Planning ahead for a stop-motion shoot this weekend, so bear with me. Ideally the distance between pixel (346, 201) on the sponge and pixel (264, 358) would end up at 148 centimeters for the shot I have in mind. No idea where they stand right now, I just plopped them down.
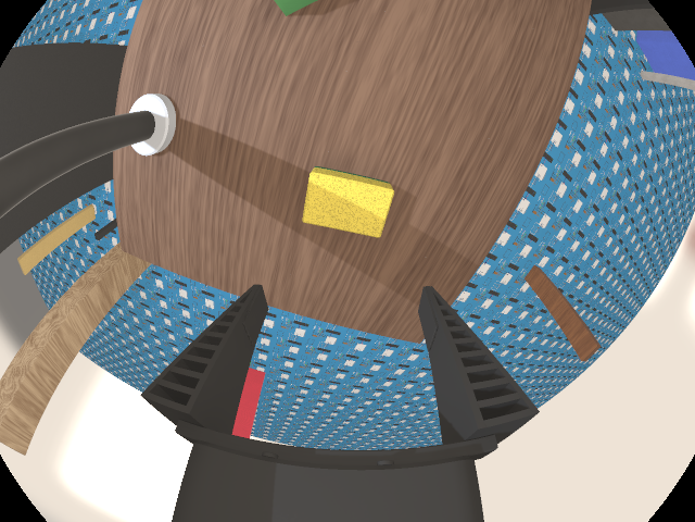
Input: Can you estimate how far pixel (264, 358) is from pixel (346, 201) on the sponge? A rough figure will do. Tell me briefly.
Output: Measured point to point, pixel (346, 201) on the sponge and pixel (264, 358) are 191 centimeters apart.
